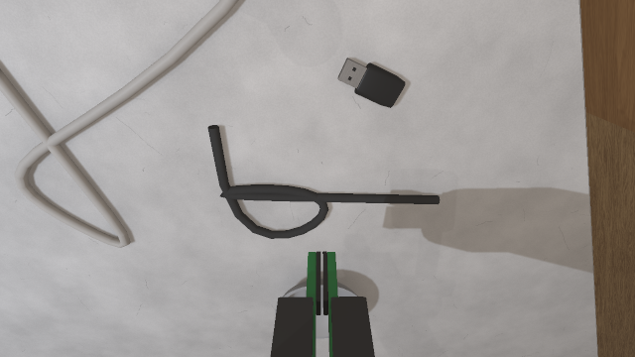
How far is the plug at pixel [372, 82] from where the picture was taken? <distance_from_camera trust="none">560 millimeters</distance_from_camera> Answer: 159 millimeters
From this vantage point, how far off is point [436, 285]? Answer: 262 millimeters
